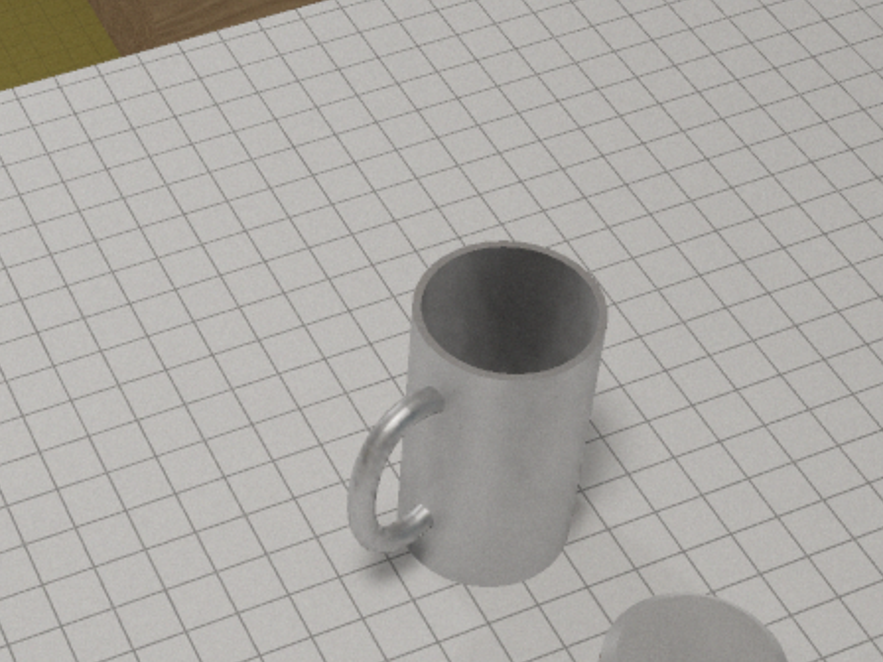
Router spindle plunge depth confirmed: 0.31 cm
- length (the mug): 13 cm
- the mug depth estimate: 67 cm
